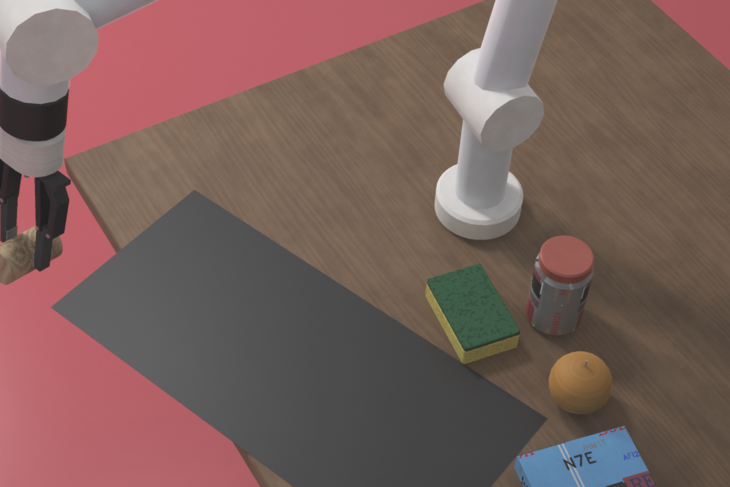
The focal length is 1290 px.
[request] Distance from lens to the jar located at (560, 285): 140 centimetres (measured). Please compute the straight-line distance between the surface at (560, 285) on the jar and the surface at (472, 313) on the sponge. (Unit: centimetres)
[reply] 10.8 centimetres
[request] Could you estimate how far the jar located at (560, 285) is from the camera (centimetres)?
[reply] 140 centimetres
